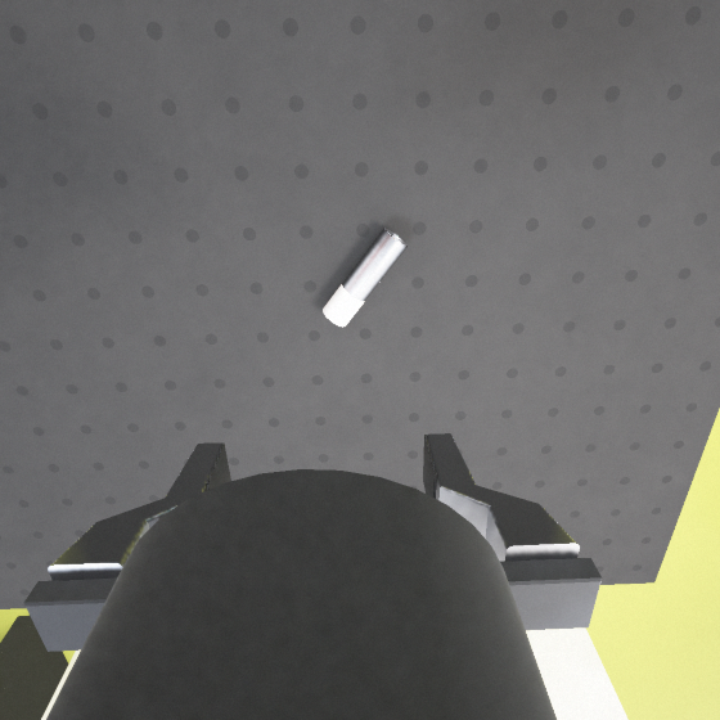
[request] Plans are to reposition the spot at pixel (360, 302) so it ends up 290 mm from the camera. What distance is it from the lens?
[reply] 303 mm.
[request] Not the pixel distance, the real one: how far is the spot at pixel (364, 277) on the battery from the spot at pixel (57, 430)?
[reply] 259 mm.
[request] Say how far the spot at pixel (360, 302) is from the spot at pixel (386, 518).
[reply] 236 mm.
